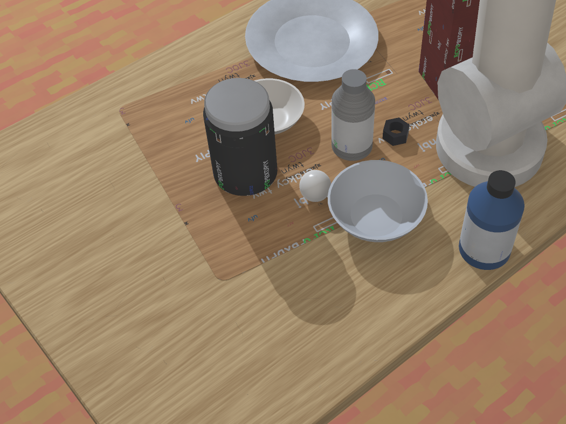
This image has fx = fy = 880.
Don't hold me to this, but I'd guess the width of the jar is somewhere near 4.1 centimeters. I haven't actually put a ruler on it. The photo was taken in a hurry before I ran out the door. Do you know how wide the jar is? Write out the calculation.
Distance ≈ 103.2 cm
Edge pixels: (207, 140), (274, 133)
Size in the image = √((274 − 207)² + (140 − 133)²) = 67 px
Actual size = distance × size in the image / focal length = 103.2 × 67 / 880 = 7.9 cm
